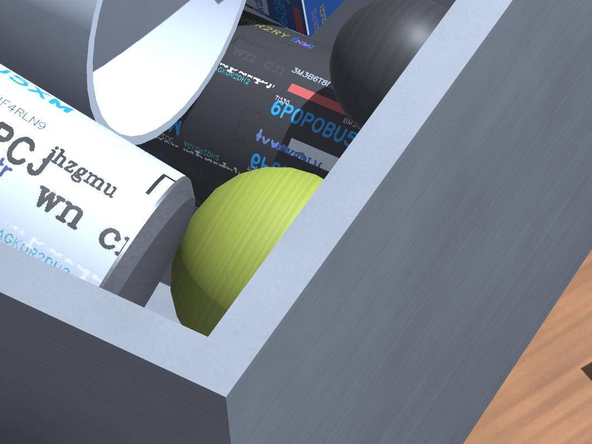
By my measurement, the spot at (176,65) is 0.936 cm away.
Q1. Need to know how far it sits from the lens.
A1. 0.936 cm can't be right. It looks like about 0.936 m.

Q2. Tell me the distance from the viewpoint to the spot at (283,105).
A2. approx. 0.929 m

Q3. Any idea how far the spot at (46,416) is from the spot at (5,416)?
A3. approx. 0.017 m

